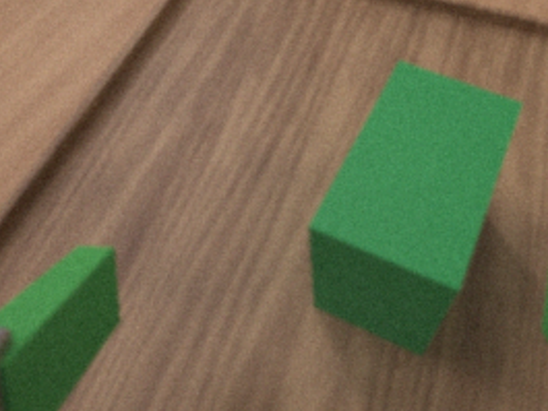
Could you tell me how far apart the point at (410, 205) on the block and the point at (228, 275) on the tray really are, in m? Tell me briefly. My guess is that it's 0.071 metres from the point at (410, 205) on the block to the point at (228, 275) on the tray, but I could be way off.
Close to 0.089 metres.
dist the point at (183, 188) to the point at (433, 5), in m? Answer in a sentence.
It comes to 0.158 metres.
